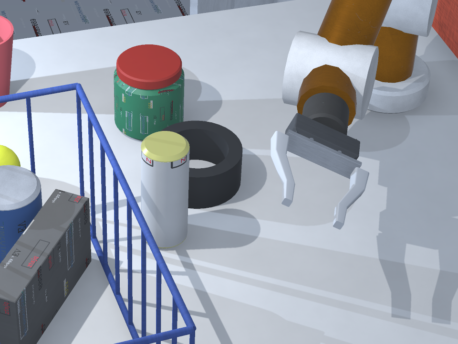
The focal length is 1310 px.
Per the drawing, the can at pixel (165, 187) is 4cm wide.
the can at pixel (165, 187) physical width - 4cm
